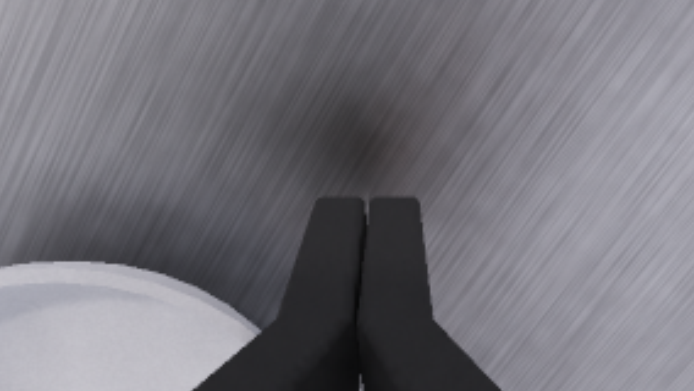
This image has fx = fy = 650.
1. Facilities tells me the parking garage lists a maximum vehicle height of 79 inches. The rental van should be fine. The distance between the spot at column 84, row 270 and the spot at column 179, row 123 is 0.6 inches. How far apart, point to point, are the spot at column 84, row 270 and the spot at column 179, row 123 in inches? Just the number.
0.6
